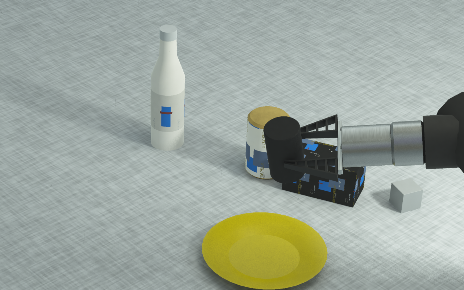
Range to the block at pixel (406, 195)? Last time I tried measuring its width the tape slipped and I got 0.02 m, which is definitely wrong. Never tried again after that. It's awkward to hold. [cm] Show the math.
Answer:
Physical span ~ 6.0 cm
Endpoints: (389, 199), (422, 191)
Apparent span = sqrt((422 - 389)**2 + (199 - 191)**2) = 34 px
Focal length ~ 1230 px
Distance = focal length * physical span / apparent span = 1230 * 6.0 / 34 = 217.1 cm
